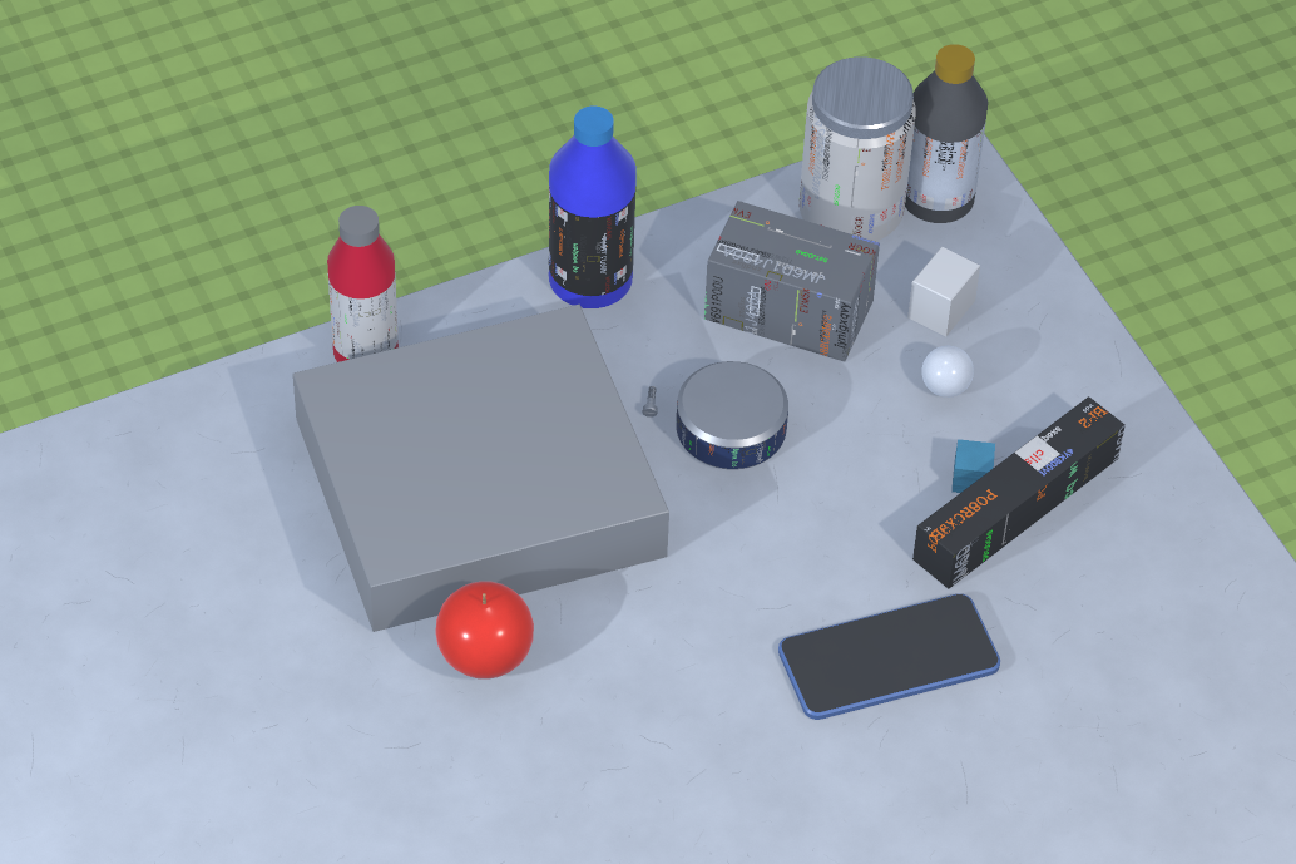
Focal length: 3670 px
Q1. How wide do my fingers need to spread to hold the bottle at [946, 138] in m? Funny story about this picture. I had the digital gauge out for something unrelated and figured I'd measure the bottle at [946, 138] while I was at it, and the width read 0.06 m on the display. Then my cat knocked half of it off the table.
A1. Measured across, the bottle at [946, 138] comes to 0.06 m.

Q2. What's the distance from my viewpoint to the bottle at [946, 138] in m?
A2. The range from the camera to the bottle at [946, 138] is 3.17 m.

